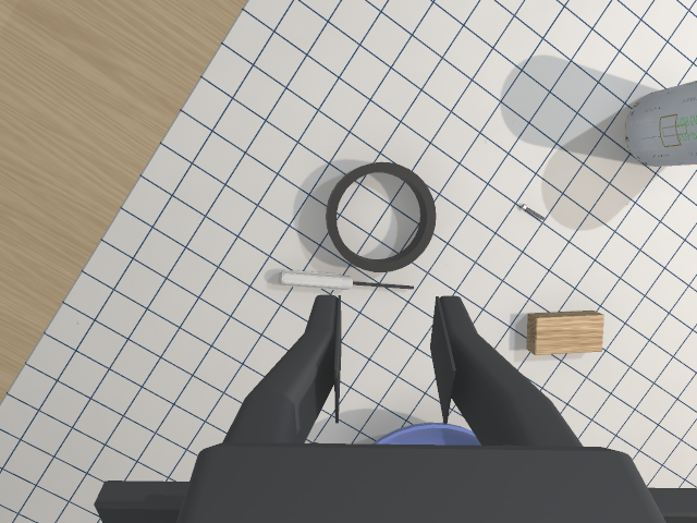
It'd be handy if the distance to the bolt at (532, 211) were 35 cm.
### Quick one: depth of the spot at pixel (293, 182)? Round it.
42 cm

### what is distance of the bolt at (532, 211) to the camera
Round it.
44 cm

